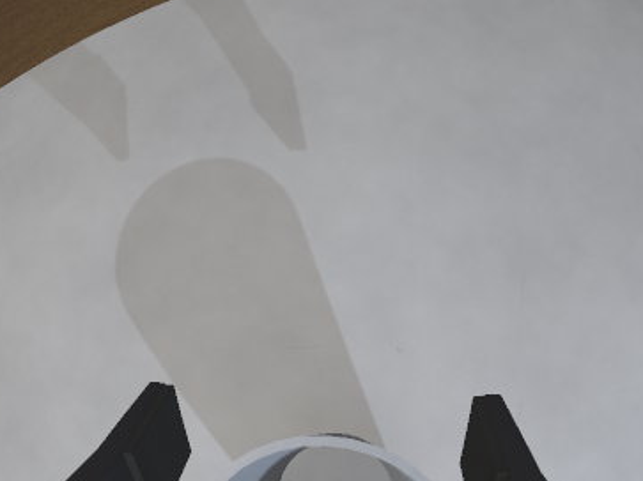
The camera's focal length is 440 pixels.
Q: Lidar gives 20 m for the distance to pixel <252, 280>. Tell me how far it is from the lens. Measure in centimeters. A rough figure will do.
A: That 20 m doesn't fit this picture. I'd estimate 20cm.
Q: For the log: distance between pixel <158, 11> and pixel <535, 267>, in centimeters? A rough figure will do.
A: Looks like 28cm.
